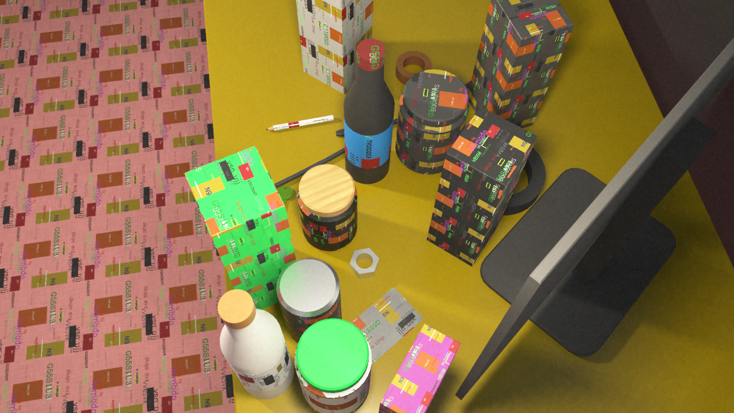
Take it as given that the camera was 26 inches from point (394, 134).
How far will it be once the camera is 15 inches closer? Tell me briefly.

Going by the figure you gave, it's 11 inches.

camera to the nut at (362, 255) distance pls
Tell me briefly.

Relative to the camera, the nut at (362, 255) sits at a depth of 23 inches.

